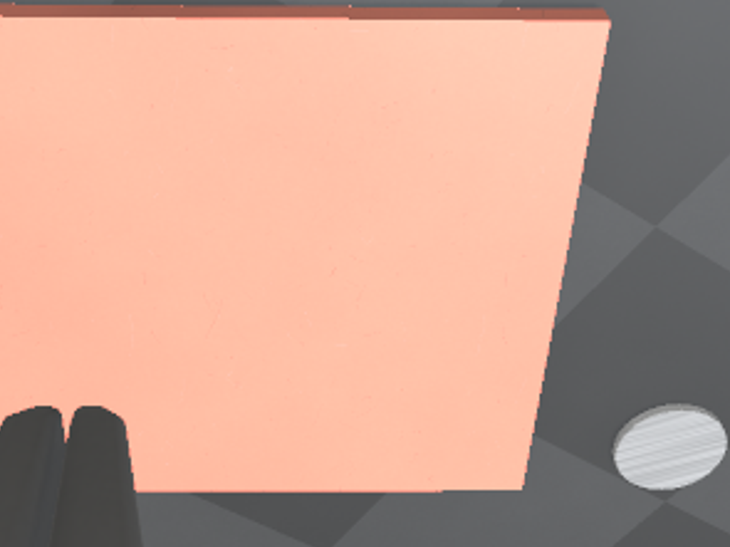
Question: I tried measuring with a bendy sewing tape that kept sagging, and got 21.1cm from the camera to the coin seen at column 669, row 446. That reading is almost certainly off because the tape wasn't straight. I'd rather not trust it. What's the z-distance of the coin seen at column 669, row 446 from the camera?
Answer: The range from the camera to the coin seen at column 669, row 446 is 23.8cm.

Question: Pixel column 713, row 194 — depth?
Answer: The depth of pixel column 713, row 194 is 20.6cm.

